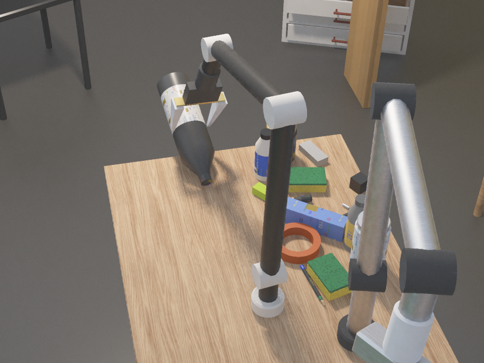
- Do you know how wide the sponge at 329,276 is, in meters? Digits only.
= 0.07
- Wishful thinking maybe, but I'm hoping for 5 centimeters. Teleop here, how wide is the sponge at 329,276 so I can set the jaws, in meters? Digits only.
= 0.07
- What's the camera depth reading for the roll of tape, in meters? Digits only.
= 1.83
